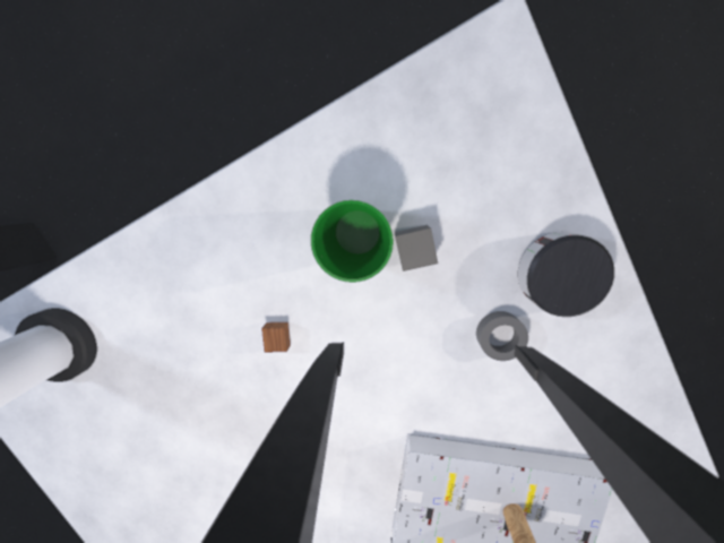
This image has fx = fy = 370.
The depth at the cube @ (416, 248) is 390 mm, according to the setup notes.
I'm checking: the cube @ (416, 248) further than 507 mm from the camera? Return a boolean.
False
